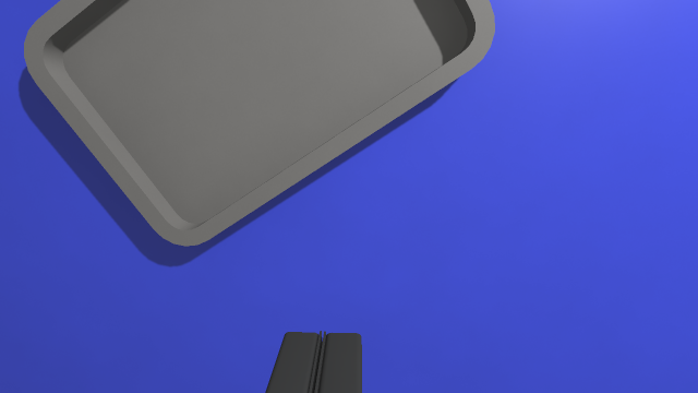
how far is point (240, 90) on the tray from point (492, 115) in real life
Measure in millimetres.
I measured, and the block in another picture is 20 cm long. 120 millimeters
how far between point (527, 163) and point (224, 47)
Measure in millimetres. 154 millimeters
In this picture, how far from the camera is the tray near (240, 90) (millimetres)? 161 millimeters
